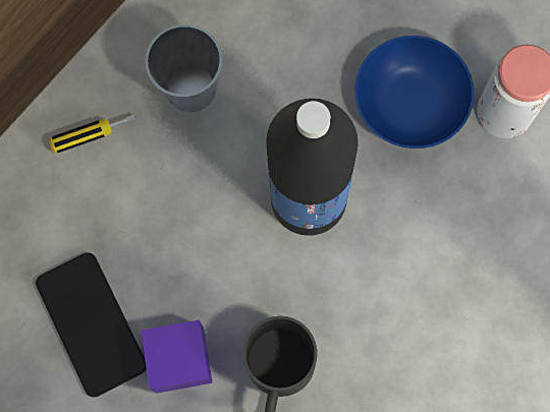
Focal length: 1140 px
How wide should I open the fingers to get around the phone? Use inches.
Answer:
2.9 inches
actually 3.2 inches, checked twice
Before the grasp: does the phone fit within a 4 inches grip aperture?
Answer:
yes
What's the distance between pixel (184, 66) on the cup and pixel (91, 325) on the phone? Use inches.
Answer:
14.2 inches
